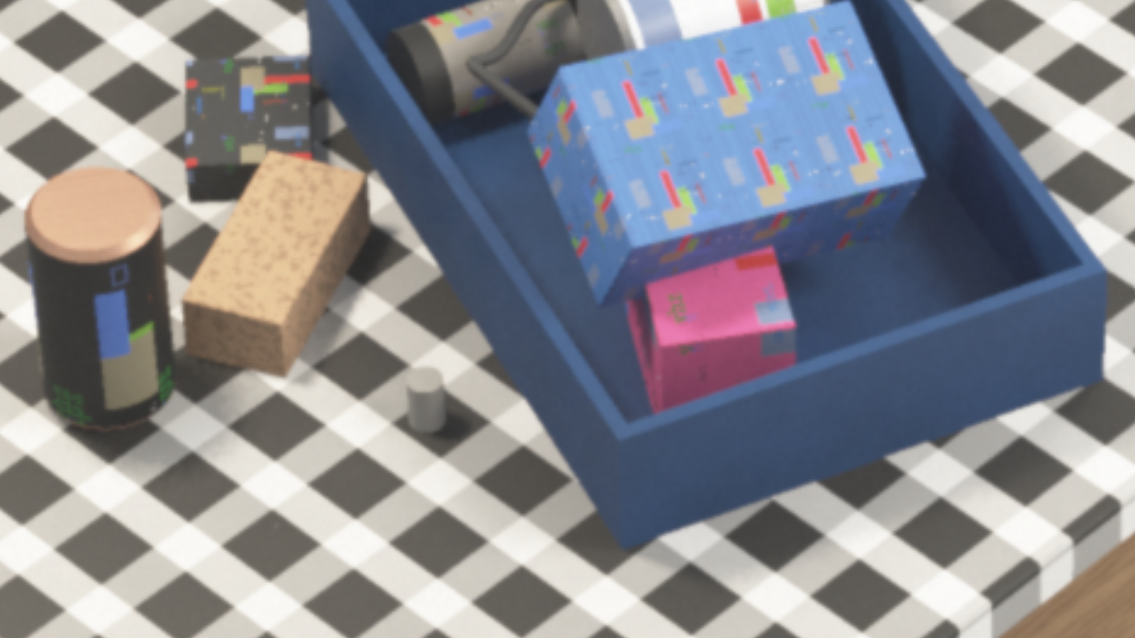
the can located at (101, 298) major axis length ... 0.13 metres
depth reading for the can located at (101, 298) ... 3.59 metres
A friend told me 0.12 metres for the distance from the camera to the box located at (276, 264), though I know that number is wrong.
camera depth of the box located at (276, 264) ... 3.68 metres
